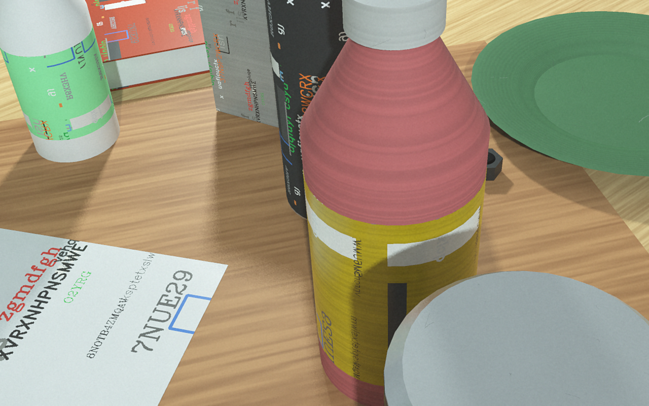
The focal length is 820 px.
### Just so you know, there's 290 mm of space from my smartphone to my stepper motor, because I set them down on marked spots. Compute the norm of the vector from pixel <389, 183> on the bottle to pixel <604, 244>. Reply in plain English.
I get 176 mm.

